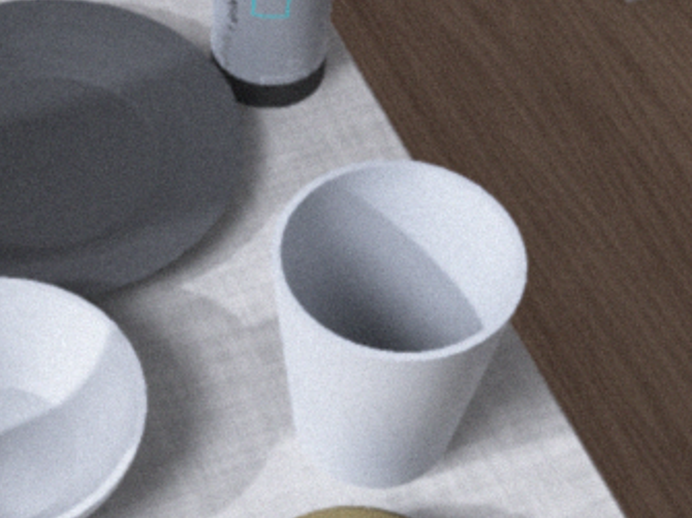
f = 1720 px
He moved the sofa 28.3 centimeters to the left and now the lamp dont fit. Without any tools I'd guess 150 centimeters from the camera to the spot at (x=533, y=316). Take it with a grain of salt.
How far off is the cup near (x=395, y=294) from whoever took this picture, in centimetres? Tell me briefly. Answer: Maybe 63.8 centimeters.
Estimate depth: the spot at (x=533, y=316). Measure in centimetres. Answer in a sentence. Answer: The spot at (x=533, y=316) sits about 178.4 centimeters away.
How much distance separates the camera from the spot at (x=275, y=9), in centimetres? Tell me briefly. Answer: Depth: 69.8 centimeters.
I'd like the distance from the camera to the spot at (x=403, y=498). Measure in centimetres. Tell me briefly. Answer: Estimated at 63 centimeters.
